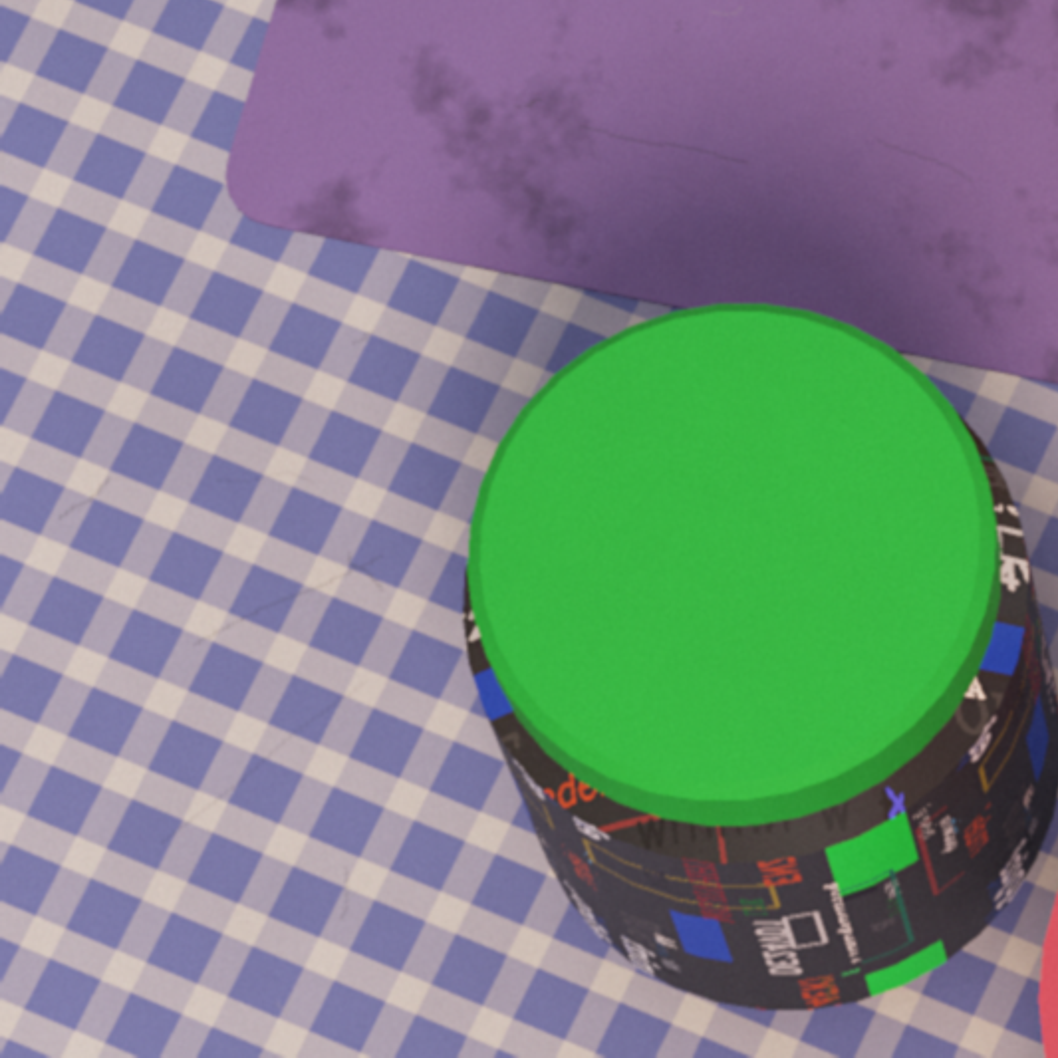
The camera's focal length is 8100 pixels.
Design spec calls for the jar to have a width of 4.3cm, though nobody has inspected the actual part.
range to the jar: 111.4cm.
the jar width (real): 7.8cm.
